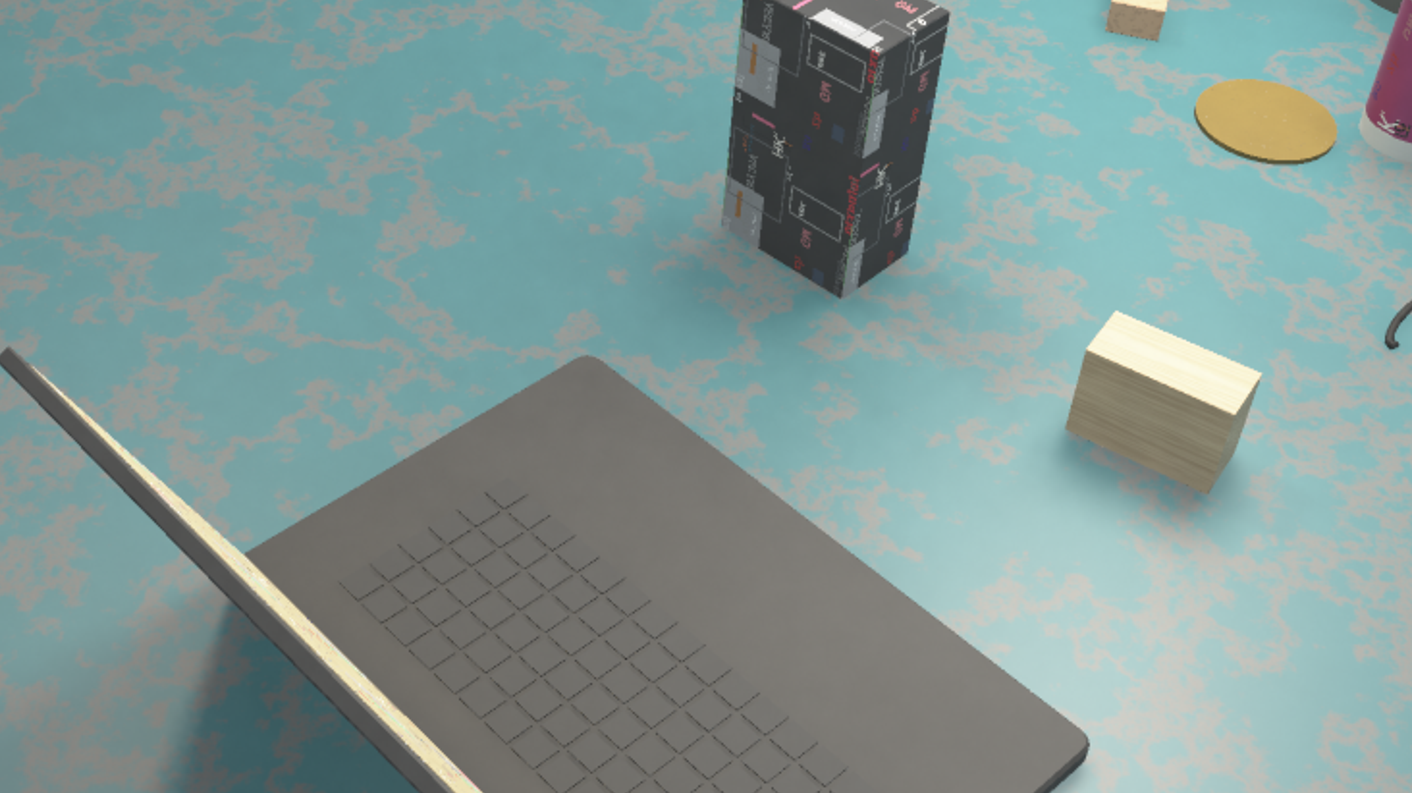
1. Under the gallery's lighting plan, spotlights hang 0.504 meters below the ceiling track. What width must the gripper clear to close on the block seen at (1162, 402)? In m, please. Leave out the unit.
0.089
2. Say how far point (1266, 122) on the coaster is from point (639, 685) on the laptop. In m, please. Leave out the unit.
0.655
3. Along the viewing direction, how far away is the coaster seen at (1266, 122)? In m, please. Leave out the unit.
1.328
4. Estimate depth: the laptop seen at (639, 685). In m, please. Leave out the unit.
0.942
